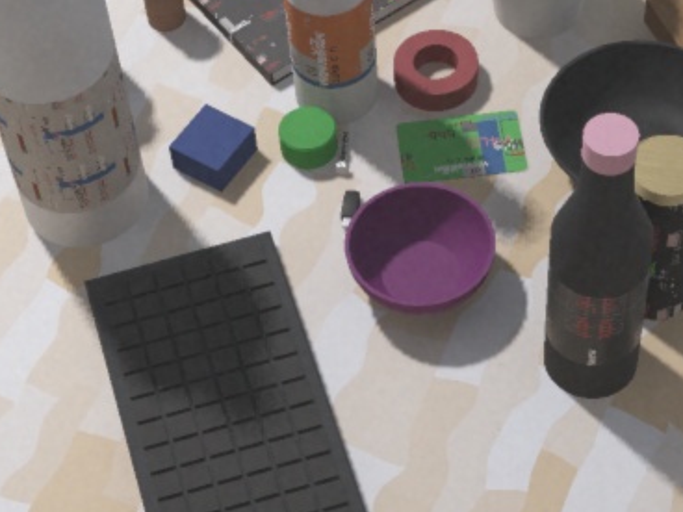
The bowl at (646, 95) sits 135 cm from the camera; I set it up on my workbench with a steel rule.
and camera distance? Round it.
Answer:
It's 135 cm away.
